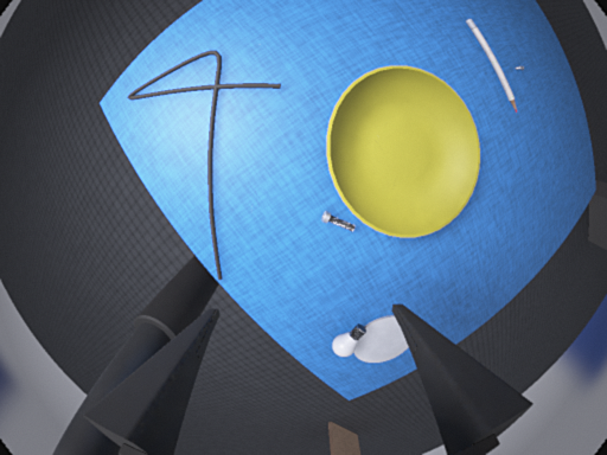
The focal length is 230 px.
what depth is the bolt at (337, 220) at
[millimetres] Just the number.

235

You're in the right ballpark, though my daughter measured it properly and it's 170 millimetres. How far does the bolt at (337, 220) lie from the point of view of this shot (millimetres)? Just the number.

170

